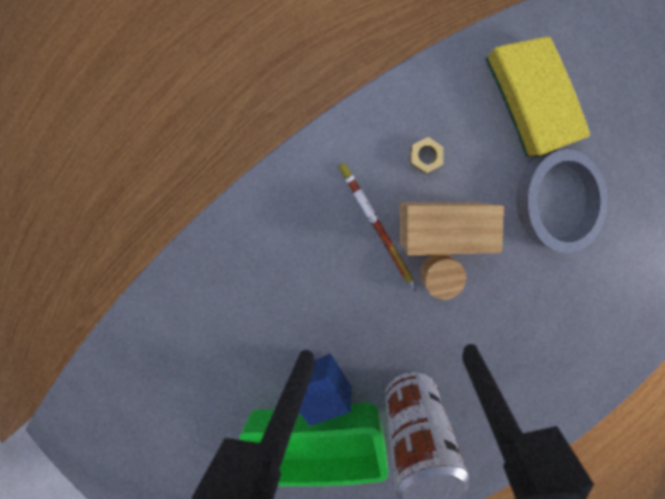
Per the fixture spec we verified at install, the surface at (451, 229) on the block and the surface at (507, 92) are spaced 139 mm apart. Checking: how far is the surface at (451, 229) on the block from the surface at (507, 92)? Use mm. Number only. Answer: 139
